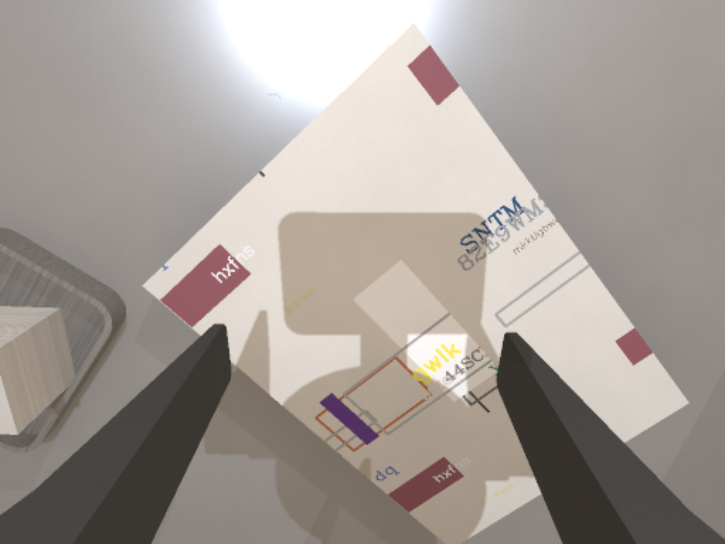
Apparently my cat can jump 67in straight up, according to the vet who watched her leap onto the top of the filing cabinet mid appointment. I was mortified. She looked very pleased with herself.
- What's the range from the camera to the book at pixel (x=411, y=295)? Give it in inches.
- About 6.1in
